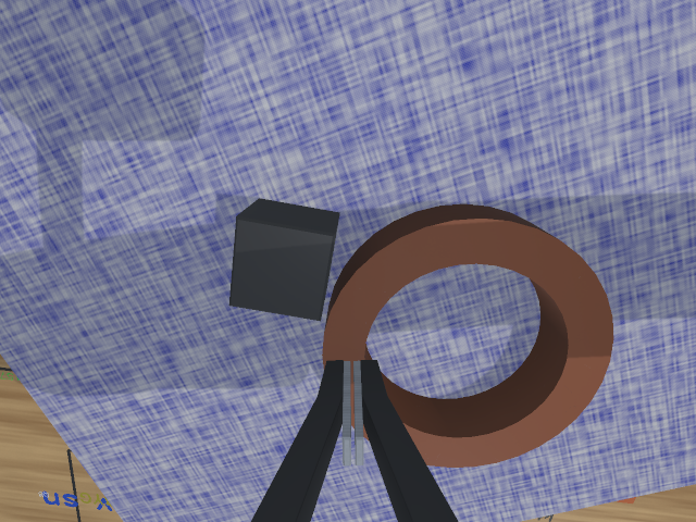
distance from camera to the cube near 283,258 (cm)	13
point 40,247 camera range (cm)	16.5
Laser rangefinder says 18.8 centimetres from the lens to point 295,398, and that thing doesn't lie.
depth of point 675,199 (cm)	15.2
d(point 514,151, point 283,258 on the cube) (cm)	9.4
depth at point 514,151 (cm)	14.8
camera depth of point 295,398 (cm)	18.8
